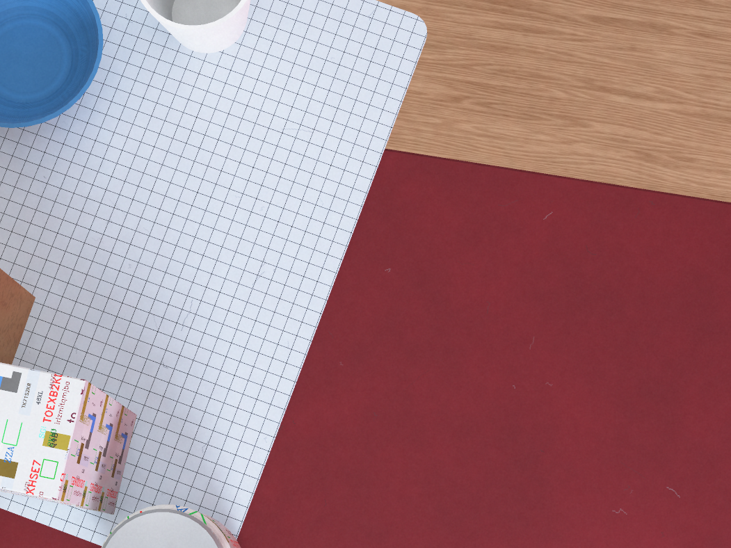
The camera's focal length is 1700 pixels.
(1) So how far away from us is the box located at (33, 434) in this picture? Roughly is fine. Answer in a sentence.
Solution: The range from the camera to the box located at (33, 434) is 0.93 meters.
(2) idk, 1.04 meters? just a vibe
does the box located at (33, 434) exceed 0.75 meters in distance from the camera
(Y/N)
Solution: Y
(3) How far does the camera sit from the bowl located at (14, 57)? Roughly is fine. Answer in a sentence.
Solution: The bowl located at (14, 57) is at a depth of 1.17 meters.
